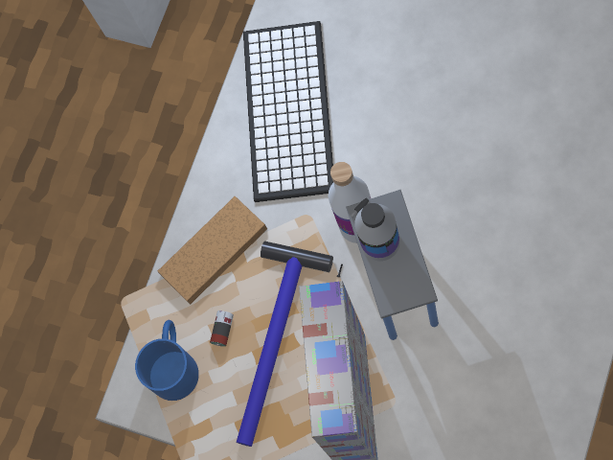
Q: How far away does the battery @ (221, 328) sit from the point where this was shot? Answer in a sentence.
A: It's 187 cm away.
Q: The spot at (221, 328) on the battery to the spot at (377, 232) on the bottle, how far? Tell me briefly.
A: Just about 37 cm.
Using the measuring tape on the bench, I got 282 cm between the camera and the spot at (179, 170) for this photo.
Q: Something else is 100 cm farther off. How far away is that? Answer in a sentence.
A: That comes to 382 cm.
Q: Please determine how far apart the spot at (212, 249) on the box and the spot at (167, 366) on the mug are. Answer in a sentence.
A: I get 19 cm.
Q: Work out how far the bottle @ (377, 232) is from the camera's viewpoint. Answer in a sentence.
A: The depth is 155 cm.
